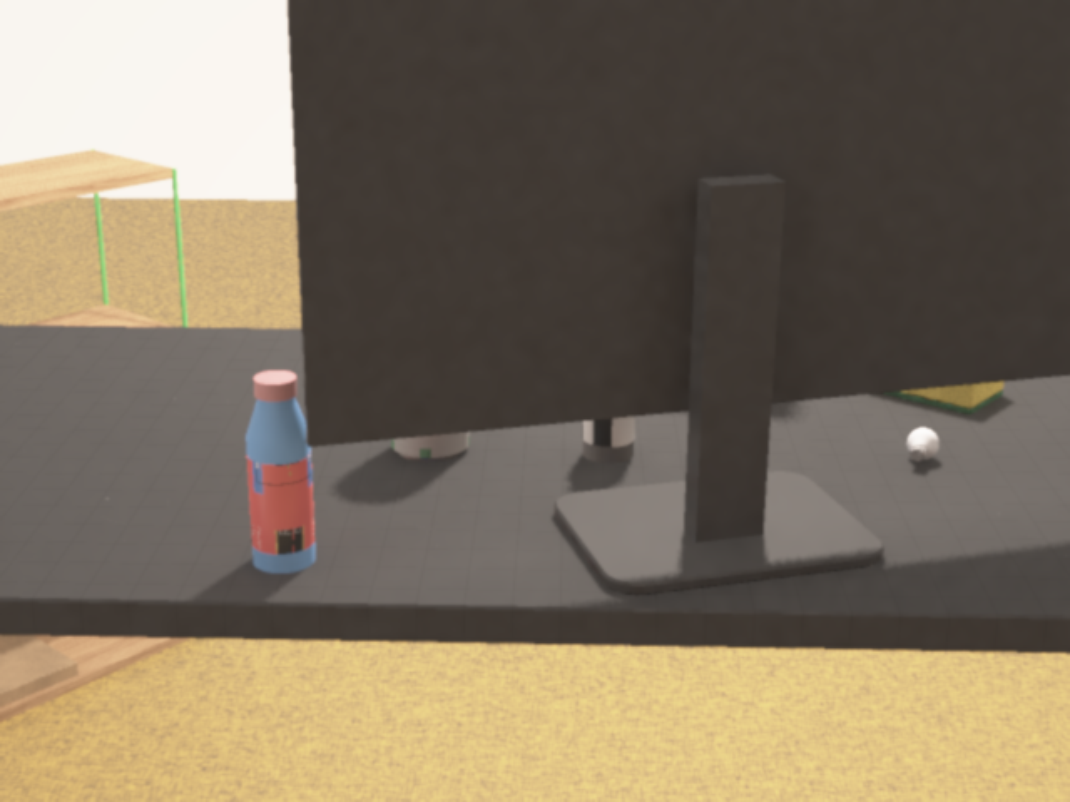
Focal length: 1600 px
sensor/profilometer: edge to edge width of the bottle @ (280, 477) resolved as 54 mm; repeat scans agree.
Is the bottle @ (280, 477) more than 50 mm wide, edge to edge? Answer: yes
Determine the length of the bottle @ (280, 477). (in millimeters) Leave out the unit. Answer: 182
